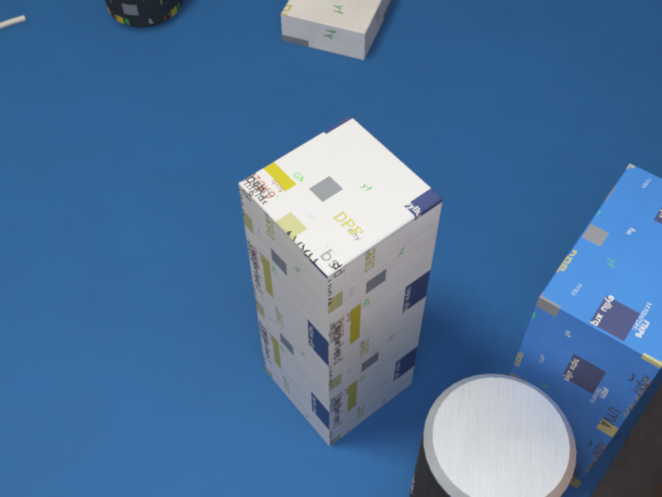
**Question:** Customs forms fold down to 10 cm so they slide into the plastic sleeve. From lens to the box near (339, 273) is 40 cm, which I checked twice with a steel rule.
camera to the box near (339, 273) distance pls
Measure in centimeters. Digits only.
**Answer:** 40

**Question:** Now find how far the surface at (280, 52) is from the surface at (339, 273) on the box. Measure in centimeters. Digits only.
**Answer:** 43.2

